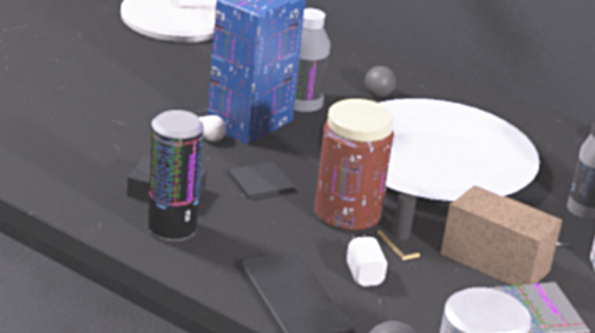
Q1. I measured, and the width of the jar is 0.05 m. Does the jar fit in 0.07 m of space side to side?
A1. Yes.

